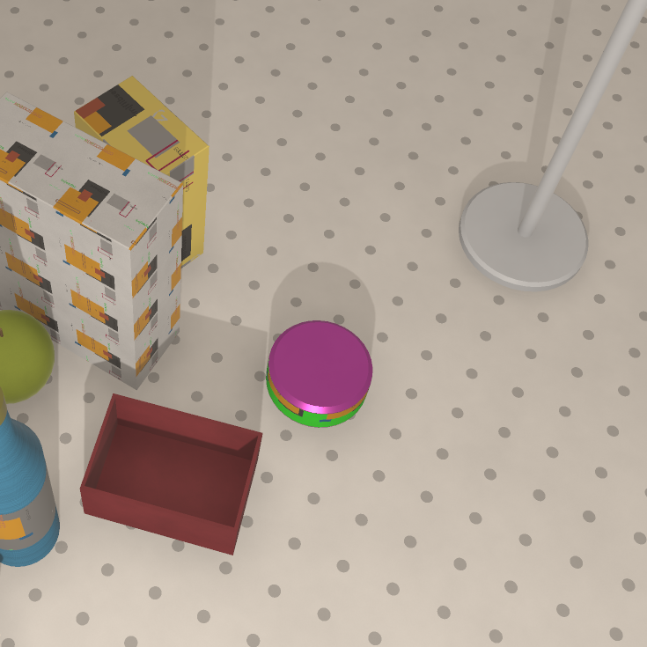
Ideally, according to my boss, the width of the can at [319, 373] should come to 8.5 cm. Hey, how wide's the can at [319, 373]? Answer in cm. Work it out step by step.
Distance from the camera ≈ 88.1 cm
Endpoints: (269, 359), (368, 388)
Span in pixels = √((368 − 269)² + (388 − 359)²) = 103 px
Focal length ≈ 1090 px
True span = distance from the camera × span in pixels / focal length = 88.1 × 103 / 1090 = 8.3 cm
